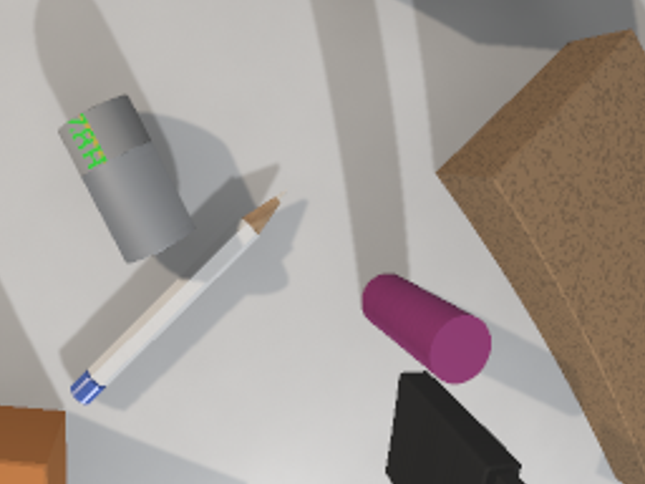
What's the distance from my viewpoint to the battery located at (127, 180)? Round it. 0.16 m.
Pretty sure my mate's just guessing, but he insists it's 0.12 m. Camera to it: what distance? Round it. 0.16 m.
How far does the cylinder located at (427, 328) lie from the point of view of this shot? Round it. 0.17 m.
